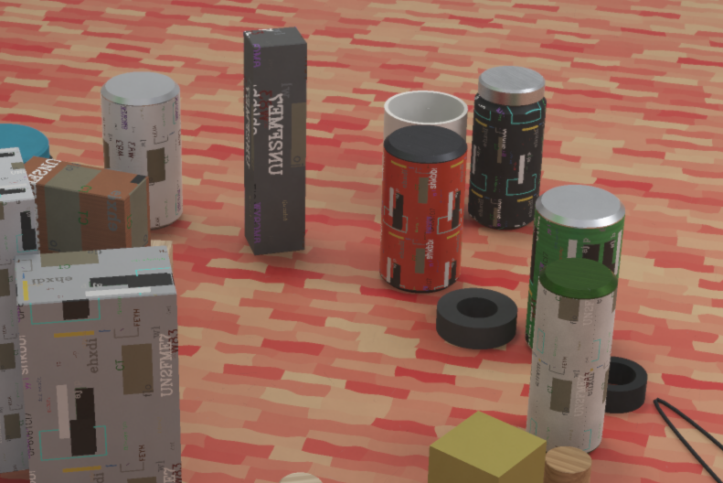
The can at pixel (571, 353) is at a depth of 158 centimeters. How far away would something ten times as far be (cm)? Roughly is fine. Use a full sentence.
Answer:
That comes to 1580 centimeters.
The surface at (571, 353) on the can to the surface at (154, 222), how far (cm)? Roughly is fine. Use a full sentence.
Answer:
The straight-line distance between the surface at (571, 353) on the can and the surface at (154, 222) is 58 centimeters.
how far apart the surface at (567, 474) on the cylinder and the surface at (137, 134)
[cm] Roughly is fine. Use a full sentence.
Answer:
The segment joining the surface at (567, 474) on the cylinder and the surface at (137, 134) has a length of 63 centimeters.
